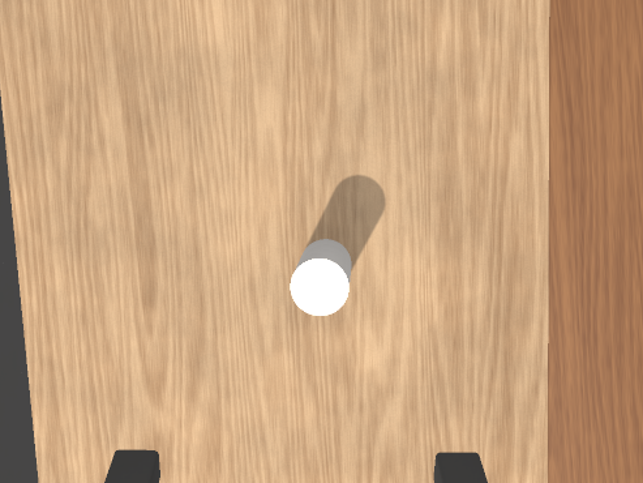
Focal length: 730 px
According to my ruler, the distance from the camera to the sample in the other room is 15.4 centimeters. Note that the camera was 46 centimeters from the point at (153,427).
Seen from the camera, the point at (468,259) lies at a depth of 43 centimeters.
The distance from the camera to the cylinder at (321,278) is 37.7 centimeters.
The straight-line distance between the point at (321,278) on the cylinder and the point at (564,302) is 15.4 centimeters.
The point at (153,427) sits 46 centimeters from the camera.
